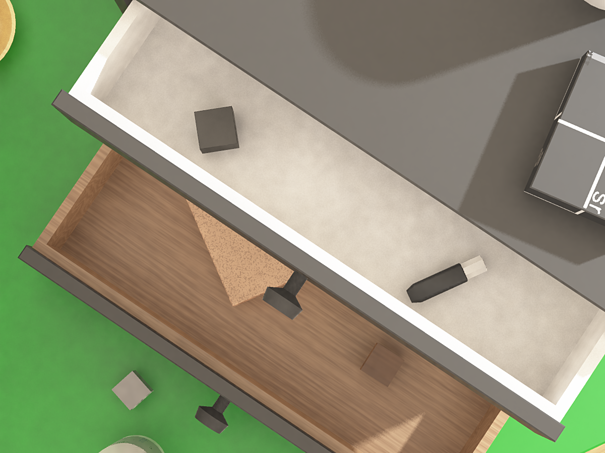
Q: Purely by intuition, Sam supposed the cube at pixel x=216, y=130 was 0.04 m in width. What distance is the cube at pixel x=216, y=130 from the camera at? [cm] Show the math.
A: True span ≈ 2.6 cm
Endpoints: (197, 132), (236, 126)
Apparent span = √((236 - 197)² + (132 - 126)²) = 39 px
Focal length ≈ 1470 px
Depth = focal length · true span / apparent span = 1470 · 2.6 / 39 = 98.0 cm
